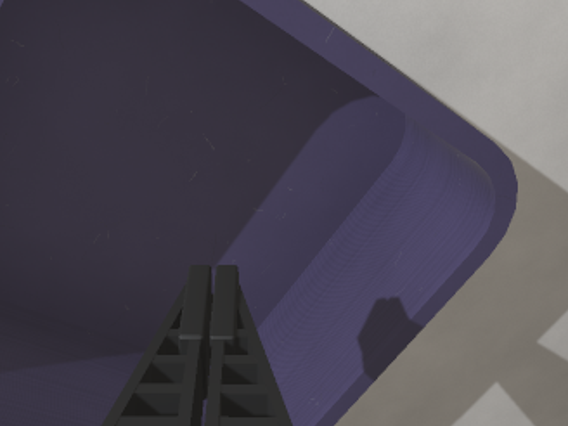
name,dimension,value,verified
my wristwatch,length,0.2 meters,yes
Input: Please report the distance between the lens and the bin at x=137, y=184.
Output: About 0.213 meters.
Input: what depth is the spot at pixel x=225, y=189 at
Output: About 0.223 meters.
